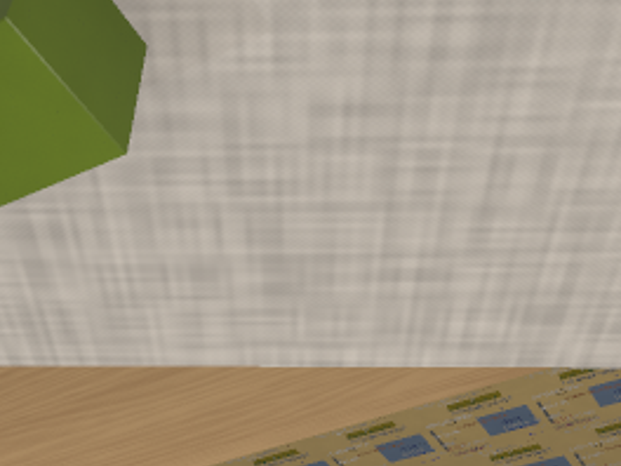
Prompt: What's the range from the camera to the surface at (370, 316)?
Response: 37.7cm

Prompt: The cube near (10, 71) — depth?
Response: 21.2cm

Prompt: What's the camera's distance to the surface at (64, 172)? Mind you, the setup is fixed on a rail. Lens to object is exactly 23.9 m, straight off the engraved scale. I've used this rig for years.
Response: It looks closer to 23.9cm, so I'd double-check that 23.9 m.

